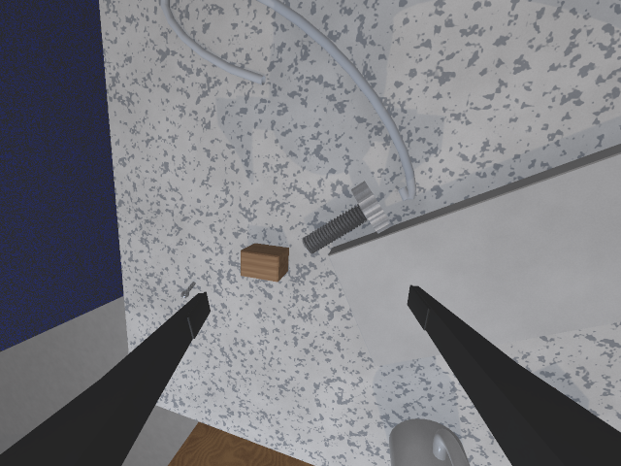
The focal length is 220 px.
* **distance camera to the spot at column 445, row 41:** 15.1 cm
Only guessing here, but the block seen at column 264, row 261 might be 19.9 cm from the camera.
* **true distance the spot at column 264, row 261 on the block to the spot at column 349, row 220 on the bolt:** 7.7 cm
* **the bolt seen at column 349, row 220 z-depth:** 16.5 cm
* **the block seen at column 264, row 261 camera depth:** 18.5 cm
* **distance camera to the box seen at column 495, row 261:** 14.8 cm
